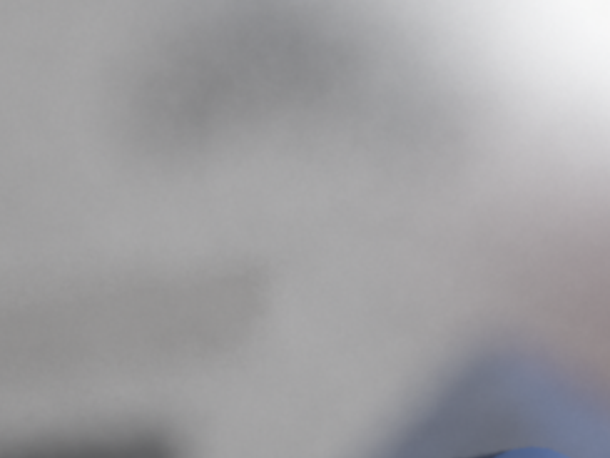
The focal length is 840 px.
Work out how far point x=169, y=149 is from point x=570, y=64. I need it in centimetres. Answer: 9.3 centimeters
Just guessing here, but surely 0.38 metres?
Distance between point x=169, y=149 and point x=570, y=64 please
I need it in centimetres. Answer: 9.3 centimeters
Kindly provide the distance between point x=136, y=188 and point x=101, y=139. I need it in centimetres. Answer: 1.4 centimeters
